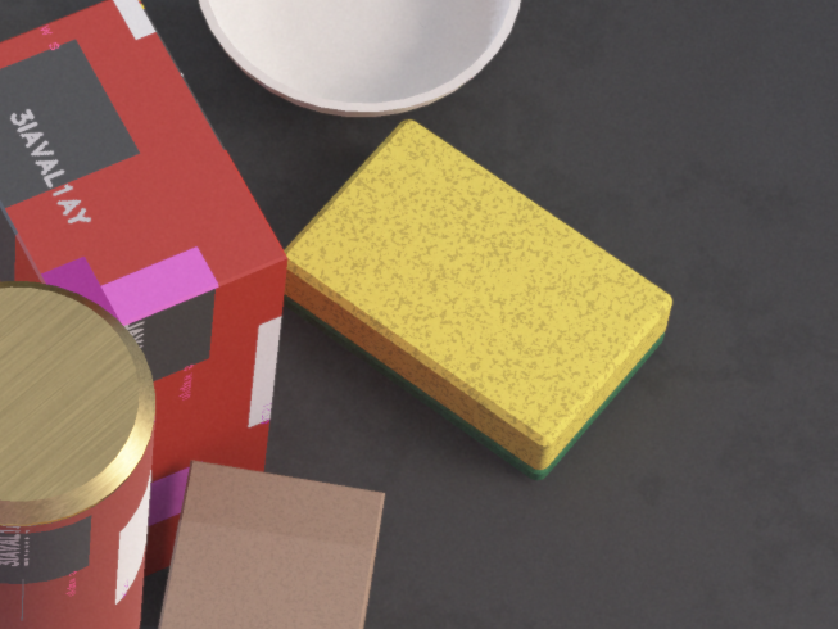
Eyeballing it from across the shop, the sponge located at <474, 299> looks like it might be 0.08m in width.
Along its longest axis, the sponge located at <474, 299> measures 0.1m.
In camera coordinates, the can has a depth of 1.26m.
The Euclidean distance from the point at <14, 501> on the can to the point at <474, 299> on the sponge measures 0.37m.
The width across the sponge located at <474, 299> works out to 0.07m.
